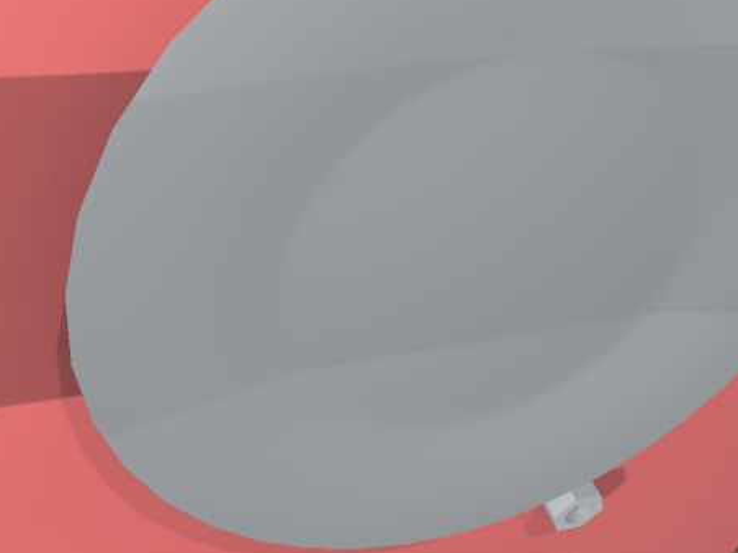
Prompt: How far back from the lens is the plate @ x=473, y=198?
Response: 8.5 inches

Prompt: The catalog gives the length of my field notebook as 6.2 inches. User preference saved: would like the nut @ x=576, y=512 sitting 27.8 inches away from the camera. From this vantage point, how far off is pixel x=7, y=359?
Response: 8.2 inches

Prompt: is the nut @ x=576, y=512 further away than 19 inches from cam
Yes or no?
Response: no

